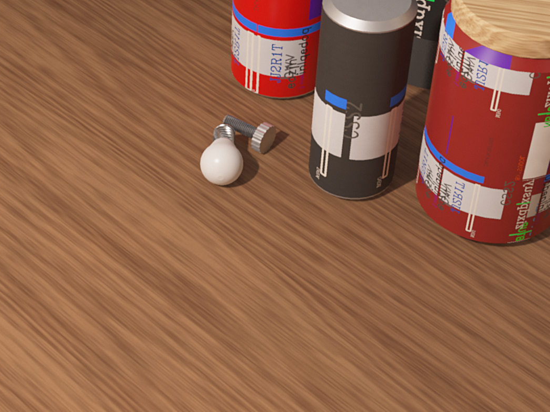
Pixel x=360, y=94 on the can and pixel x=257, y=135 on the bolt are 10cm apart.
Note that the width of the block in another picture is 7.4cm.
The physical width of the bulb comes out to 2.4cm.
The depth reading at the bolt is 83.2cm.
